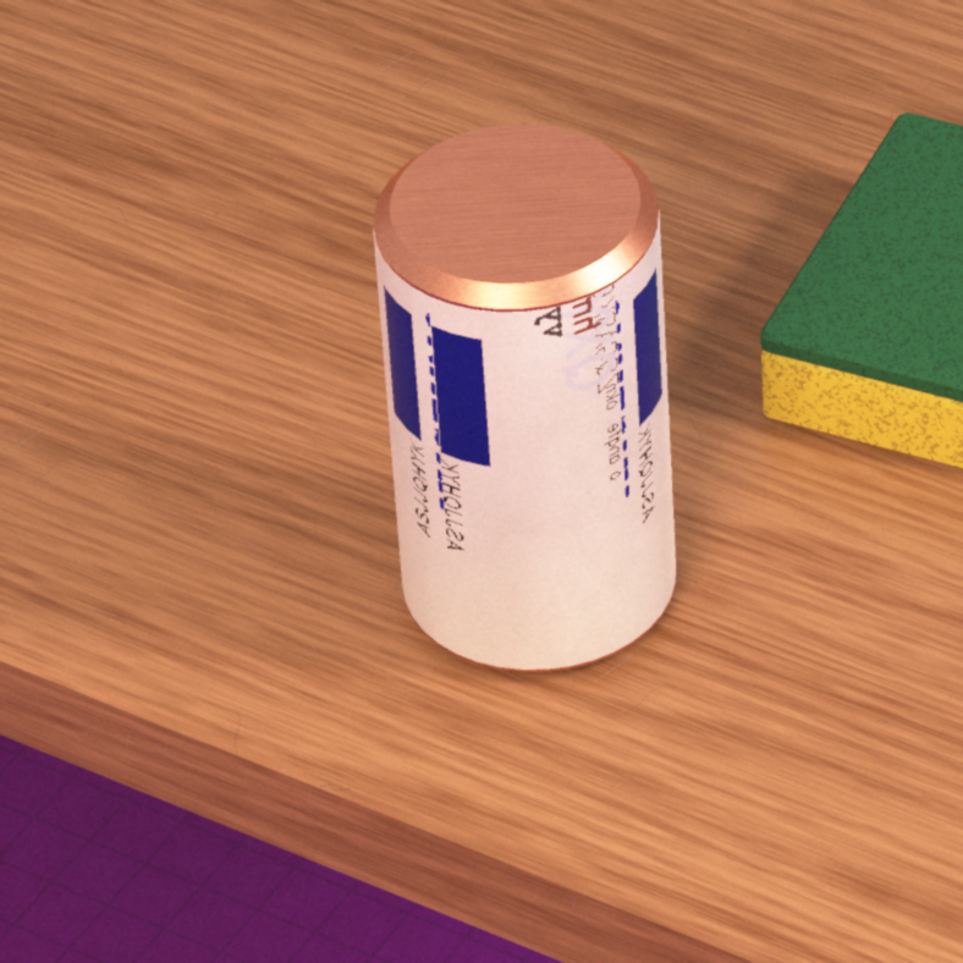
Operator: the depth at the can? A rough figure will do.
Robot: 5 feet
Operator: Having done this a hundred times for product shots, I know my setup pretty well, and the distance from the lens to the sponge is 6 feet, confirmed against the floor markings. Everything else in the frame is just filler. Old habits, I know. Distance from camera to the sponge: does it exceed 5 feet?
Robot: yes
